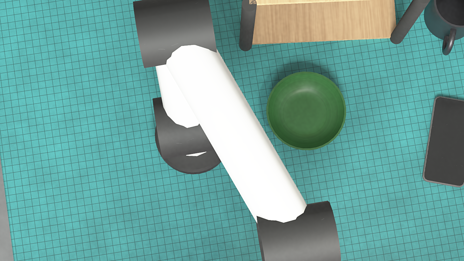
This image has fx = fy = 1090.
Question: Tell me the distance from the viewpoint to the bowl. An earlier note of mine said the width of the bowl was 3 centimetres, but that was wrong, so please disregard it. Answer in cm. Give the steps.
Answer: Physical size ≈ 12.7 cm
Edges: (266, 110), (345, 110)
Size in pixels = 345 - 266 = 79 px
Depth = focal length * physical size / size in pixels = 1090 * 12.7 / 79 = 175.2 cm
